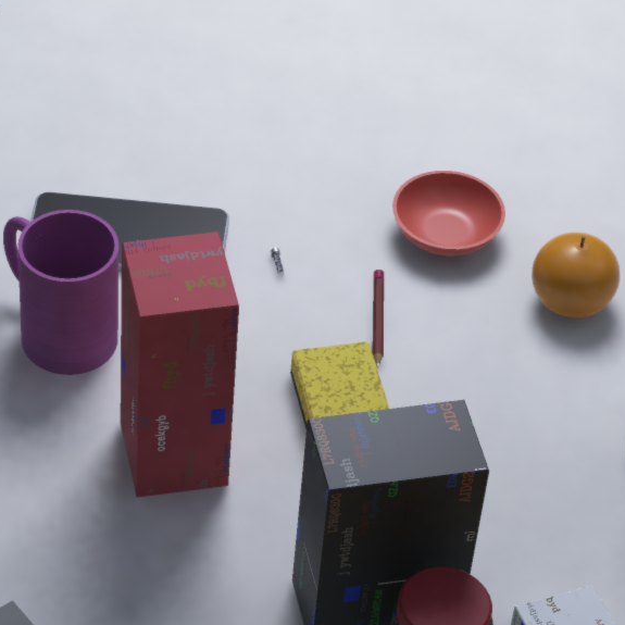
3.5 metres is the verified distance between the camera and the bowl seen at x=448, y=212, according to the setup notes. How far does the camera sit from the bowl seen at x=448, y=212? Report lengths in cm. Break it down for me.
Depth ≈ 350.0 cm (from the question)
Answer: 350.0 cm
